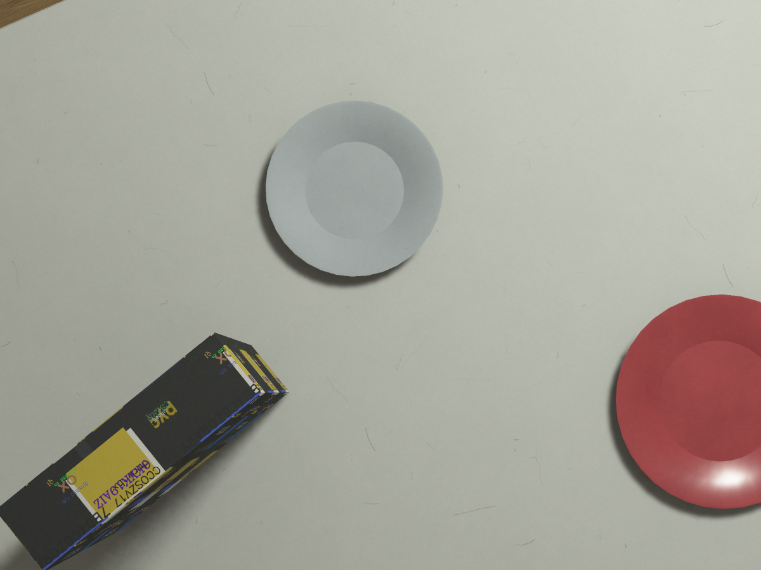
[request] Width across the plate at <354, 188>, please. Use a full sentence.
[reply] The physical width of the plate at <354, 188> comes out to 16 centimetres.
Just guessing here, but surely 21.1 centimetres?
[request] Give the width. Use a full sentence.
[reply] Width-wise, the plate at <354, 188> comes in at 16 centimetres.
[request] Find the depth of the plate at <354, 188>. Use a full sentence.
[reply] The depth at the plate at <354, 188> is 127.8 centimetres.
